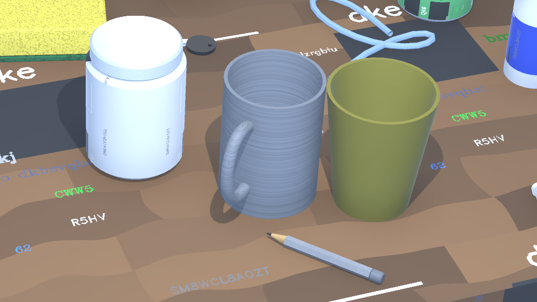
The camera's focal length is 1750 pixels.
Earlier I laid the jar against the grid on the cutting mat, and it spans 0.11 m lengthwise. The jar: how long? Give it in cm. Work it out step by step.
Actual size = 11.0 cm (from the question)
Answer: 11.0 cm
